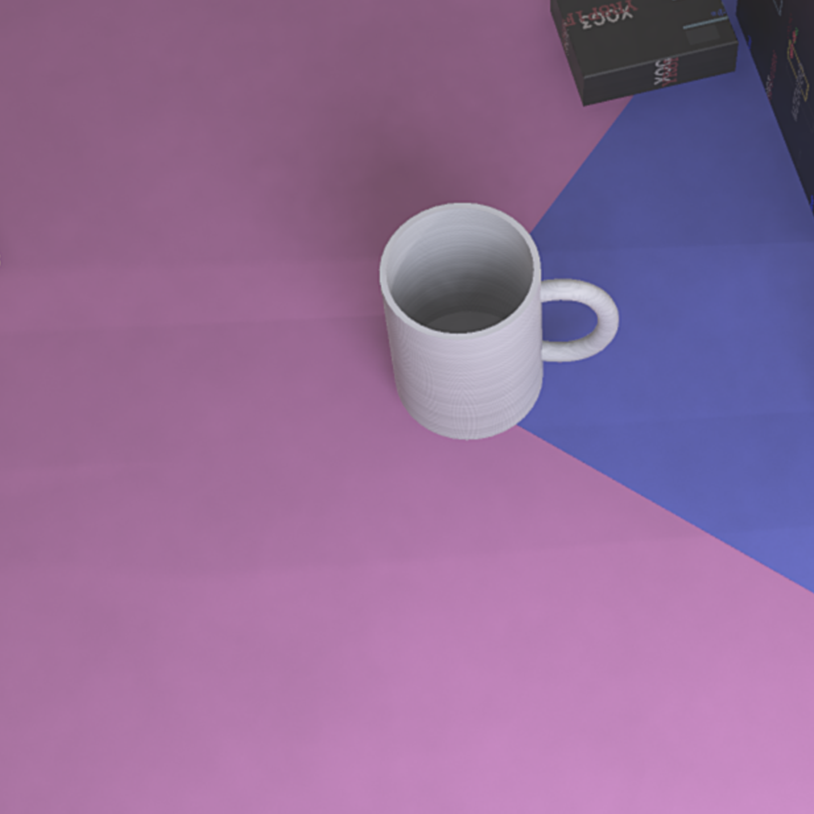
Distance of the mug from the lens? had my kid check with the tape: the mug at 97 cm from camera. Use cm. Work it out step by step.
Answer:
Depth: about 97.0 cm, as given
No estimate is needed, so the answer is 97.0 cm.
